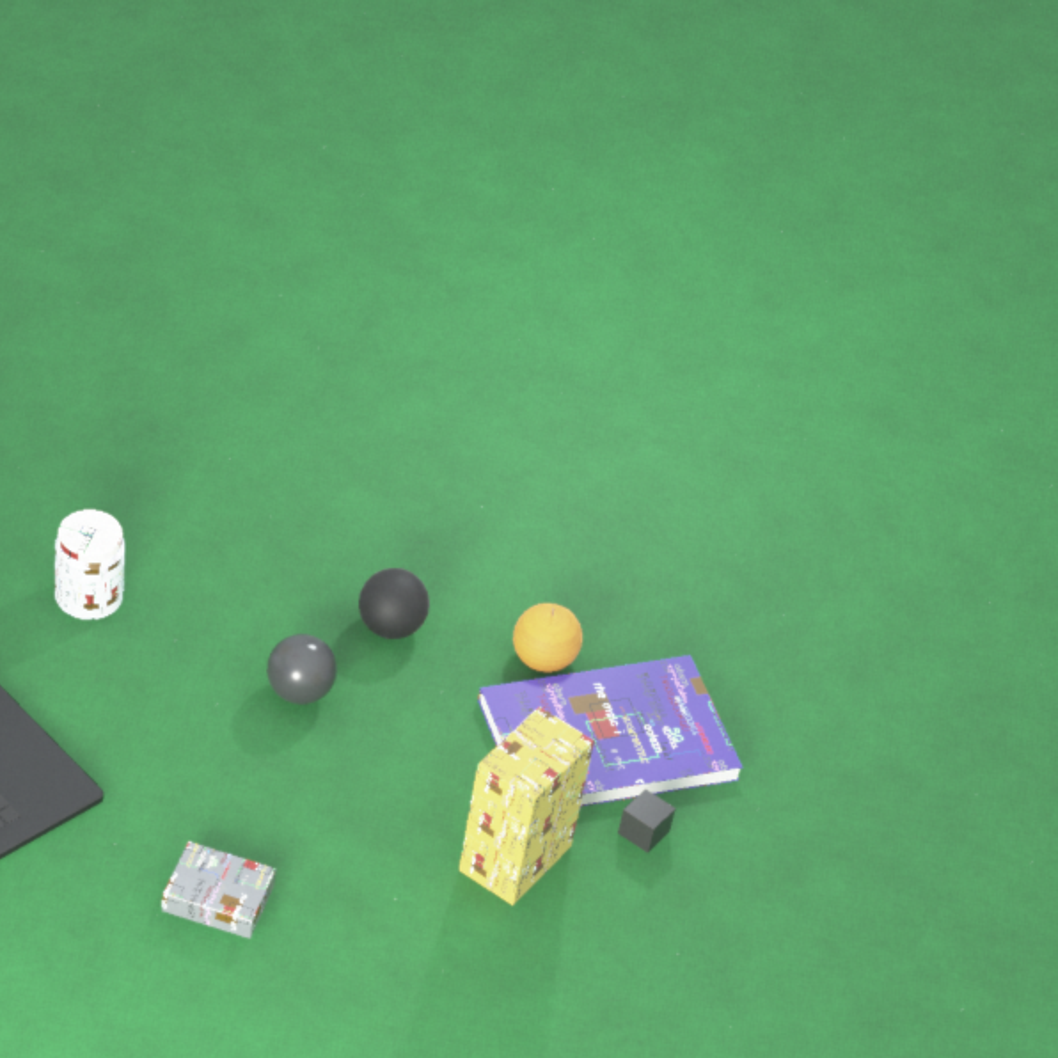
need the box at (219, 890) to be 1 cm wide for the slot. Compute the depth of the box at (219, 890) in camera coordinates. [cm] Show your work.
True size: about 9.3 cm
Opposite edges: (173, 875), (264, 904)
Size in pixels = sqrt((264 - 173)^2 + (904 - 875)^2) = 96 px
Focal length: about 3020 px
Distance from the camera = focal length * true size / size in pixels = 3020 * 9.3 / 96 = 292.6 cm
